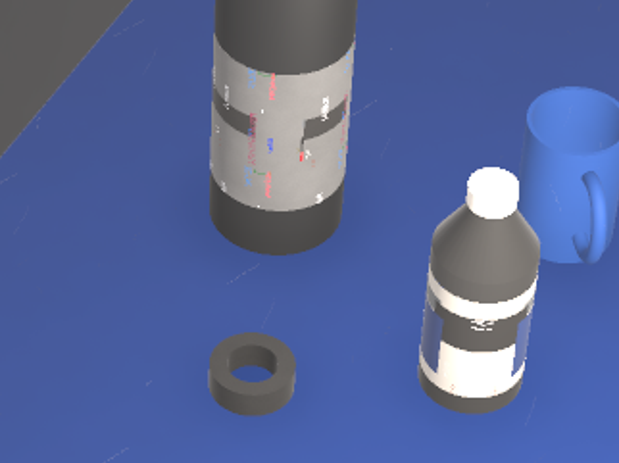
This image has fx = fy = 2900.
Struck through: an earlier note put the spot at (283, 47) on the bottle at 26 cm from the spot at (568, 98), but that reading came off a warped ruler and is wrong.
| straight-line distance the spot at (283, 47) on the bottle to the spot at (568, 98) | 22 cm |
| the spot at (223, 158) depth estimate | 185 cm |
